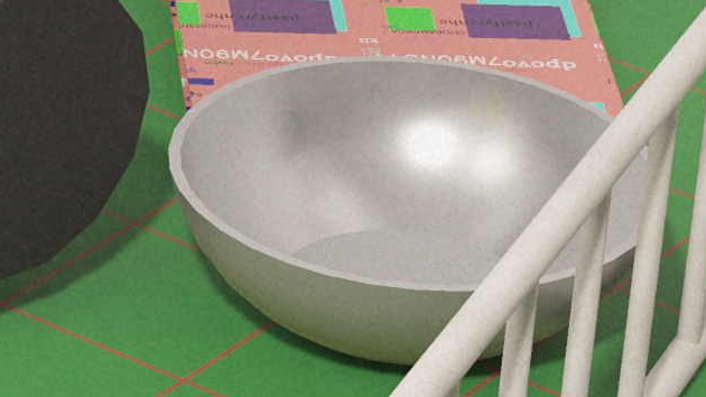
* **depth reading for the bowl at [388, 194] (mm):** 1229
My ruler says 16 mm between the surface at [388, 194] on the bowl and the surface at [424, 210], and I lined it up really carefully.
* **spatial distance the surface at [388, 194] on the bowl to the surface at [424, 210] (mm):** 16
